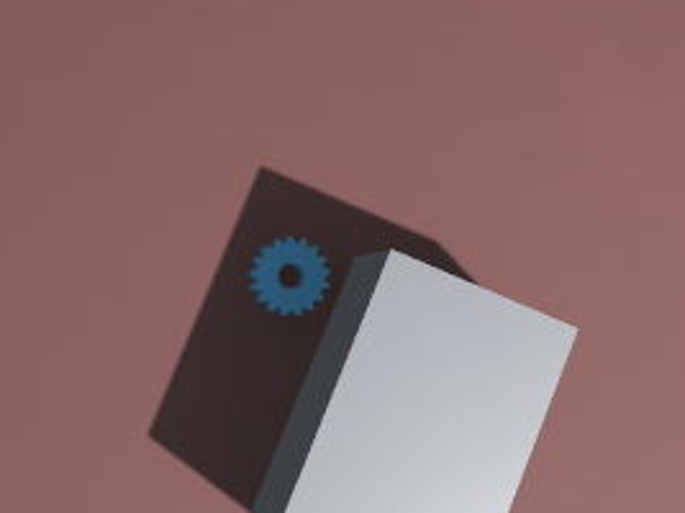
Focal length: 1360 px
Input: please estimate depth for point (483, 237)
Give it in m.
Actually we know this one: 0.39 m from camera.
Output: 0.39 m.
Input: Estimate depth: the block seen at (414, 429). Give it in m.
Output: 0.332 m.
